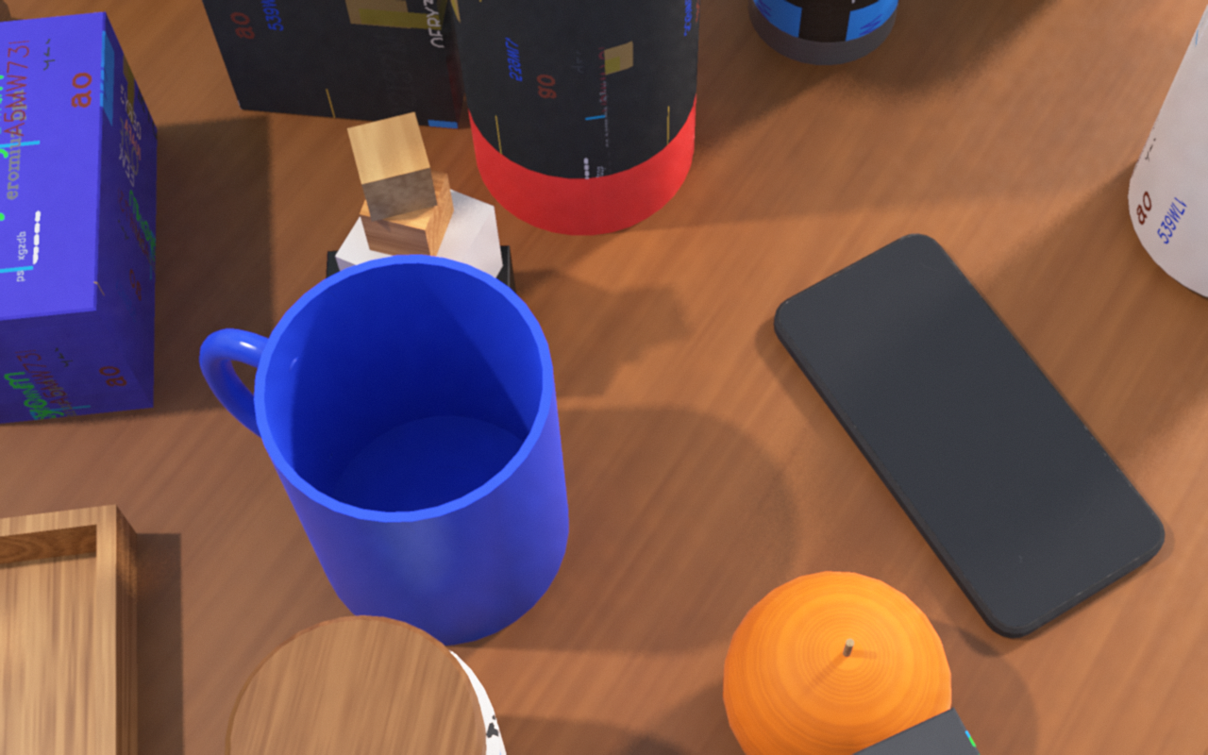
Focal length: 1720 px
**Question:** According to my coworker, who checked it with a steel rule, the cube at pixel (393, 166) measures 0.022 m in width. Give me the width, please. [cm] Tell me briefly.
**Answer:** The true width of the cube at pixel (393, 166) is 2.2 centimeters.

